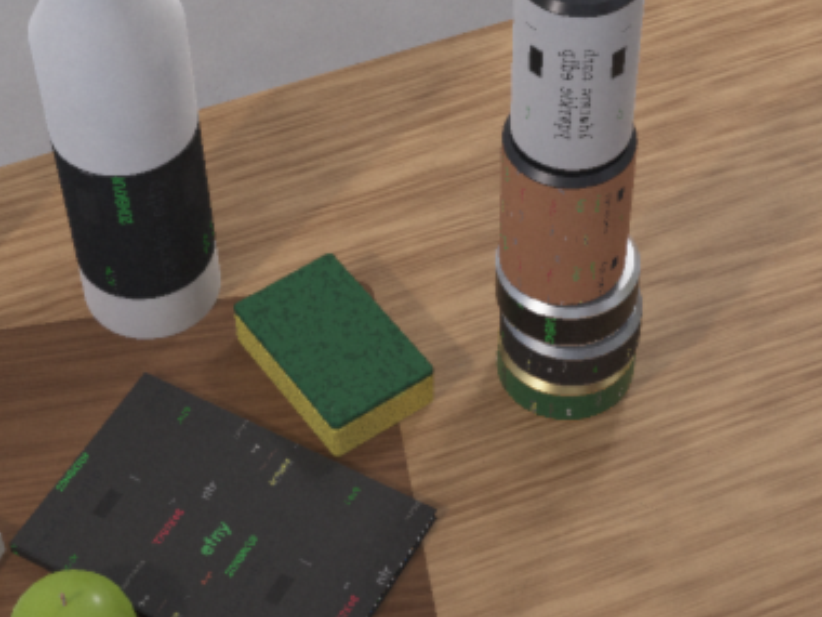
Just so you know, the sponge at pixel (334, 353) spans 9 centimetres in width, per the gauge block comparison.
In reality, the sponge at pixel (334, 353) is 9 centimetres wide.
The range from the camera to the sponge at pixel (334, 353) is 148 centimetres.
